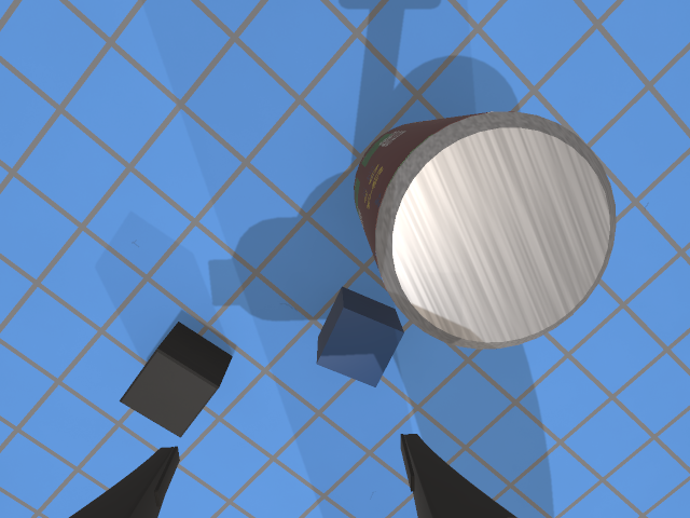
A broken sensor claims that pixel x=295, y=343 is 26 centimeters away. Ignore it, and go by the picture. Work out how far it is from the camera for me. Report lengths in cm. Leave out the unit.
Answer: 26.2
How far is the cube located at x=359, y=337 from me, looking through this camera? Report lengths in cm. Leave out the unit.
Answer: 22.8
